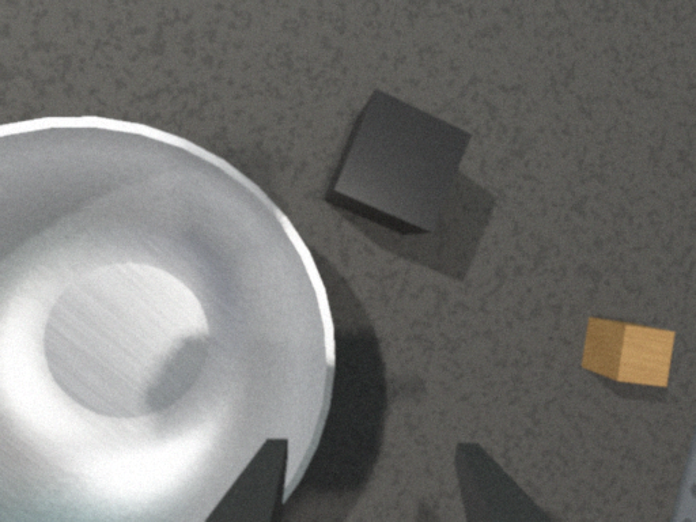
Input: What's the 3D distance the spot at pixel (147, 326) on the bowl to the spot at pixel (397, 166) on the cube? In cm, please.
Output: 13.2 centimetres
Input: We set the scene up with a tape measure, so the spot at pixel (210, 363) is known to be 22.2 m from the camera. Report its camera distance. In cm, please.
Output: That 22.2 m doesn't fit this picture. I'd estimate 22.2 centimetres.
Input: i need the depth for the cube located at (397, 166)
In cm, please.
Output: 19.3 centimetres
